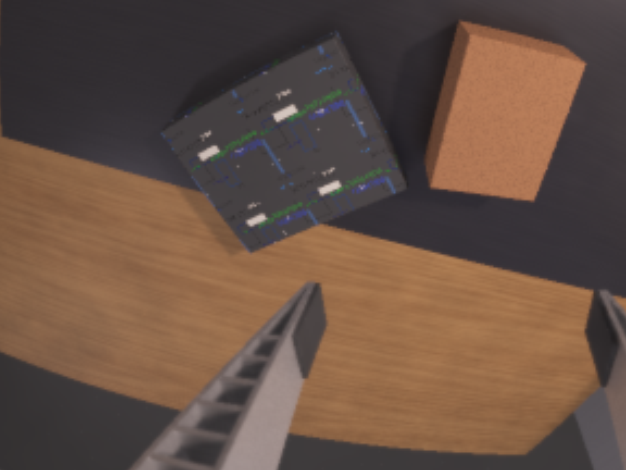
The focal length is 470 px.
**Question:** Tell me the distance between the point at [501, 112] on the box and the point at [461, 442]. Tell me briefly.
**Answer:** Somewhere around 55.3 centimetres.

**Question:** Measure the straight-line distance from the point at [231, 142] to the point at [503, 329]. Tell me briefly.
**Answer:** Roughly 34.7 centimetres in a straight line.

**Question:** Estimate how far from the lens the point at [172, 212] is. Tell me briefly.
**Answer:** Looks like 41.9 centimetres.

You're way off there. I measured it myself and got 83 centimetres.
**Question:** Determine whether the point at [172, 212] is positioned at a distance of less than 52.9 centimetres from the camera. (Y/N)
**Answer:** N

